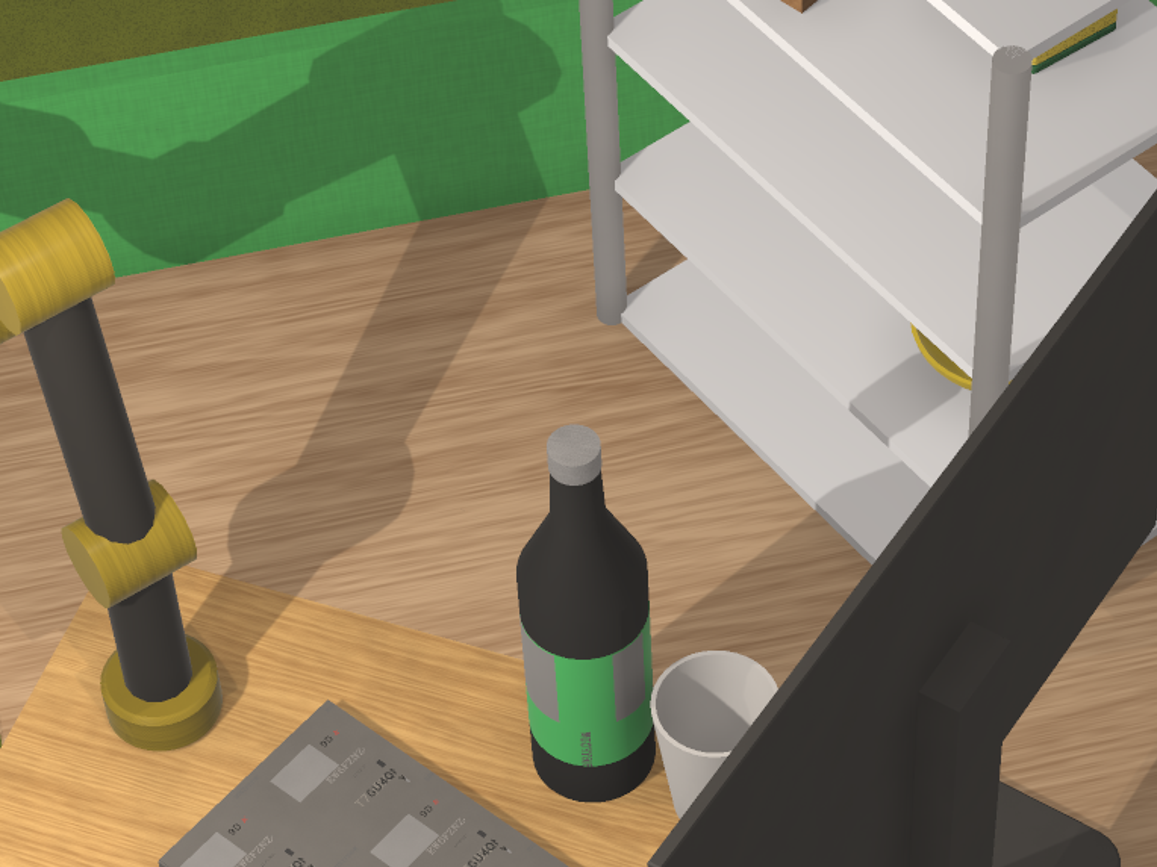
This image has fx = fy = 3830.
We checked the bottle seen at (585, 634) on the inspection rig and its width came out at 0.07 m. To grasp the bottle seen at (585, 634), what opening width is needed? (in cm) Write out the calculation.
Real size ~ 7.0 cm (your figure)
Answer: 7.0 cm
